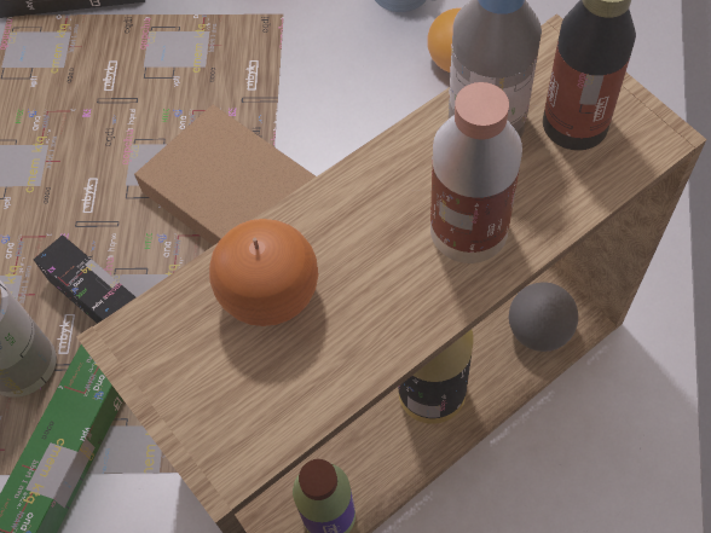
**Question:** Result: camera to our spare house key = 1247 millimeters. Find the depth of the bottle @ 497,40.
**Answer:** about 590 millimeters

